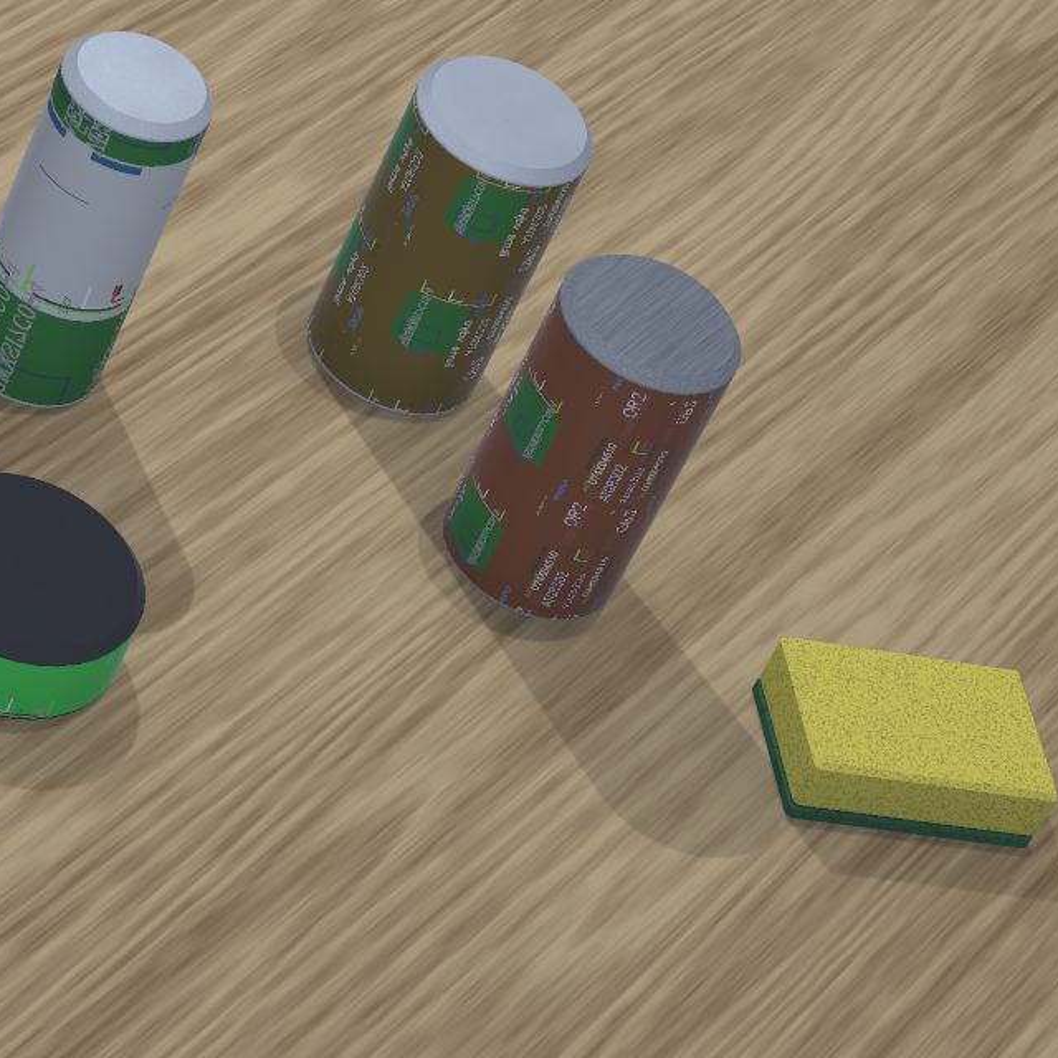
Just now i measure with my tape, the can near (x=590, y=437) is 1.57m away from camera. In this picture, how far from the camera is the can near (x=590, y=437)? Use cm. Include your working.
Distance ≈ 157.0 cm, as given
No estimate is needed, so the answer is 157.0 cm.
